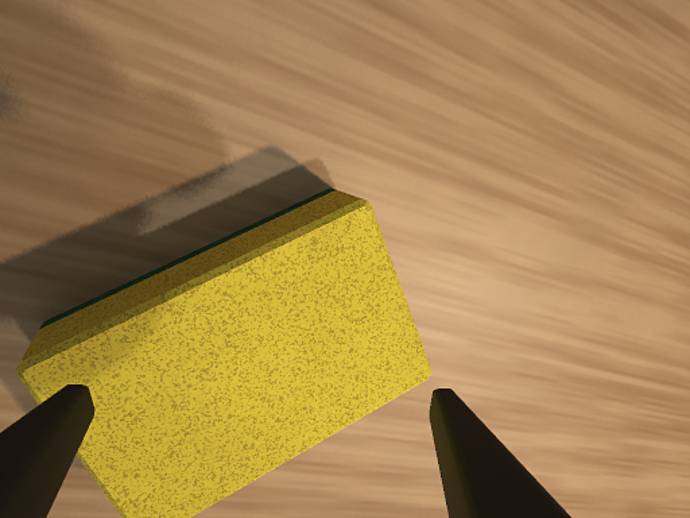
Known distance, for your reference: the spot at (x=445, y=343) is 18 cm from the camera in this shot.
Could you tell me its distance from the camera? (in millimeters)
180 millimeters
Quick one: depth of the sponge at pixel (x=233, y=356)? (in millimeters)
125 millimeters
